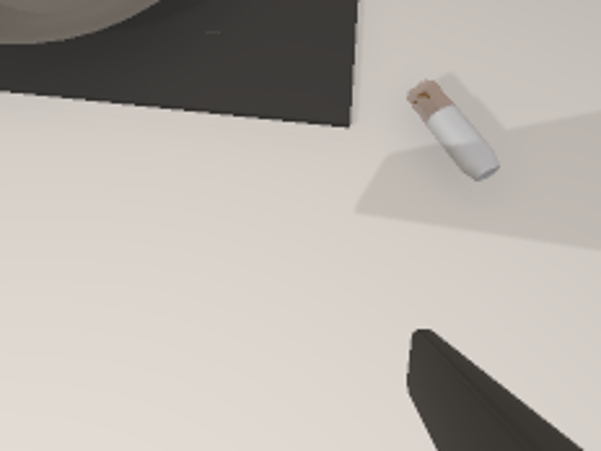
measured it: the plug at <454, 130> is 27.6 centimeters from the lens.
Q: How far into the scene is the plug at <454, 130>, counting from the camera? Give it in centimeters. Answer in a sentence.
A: The range from the camera to the plug at <454, 130> is 27.6 centimeters.
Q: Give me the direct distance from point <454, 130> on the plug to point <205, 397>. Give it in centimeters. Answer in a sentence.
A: Going straight from point <454, 130> on the plug to point <205, 397> covers 16 centimeters.
